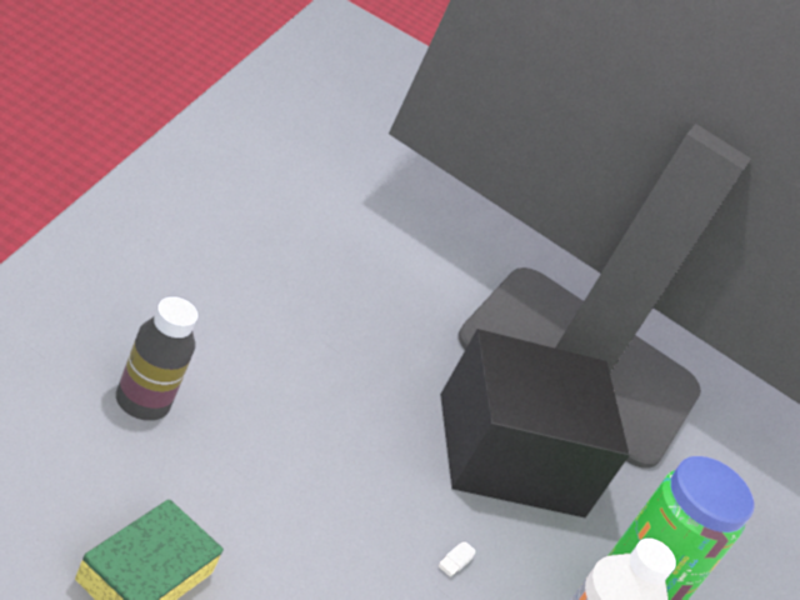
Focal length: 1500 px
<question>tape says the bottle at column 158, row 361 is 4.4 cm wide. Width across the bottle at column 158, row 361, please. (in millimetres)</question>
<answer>You said it's 44 millimetres.</answer>
